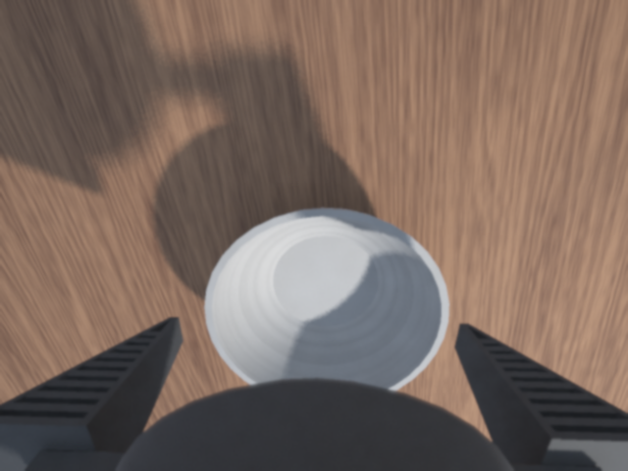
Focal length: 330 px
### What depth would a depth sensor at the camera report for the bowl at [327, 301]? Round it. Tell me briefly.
The camera is separated from the bowl at [327, 301] by 17 cm.

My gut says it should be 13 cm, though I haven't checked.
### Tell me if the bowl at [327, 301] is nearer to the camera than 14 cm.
no

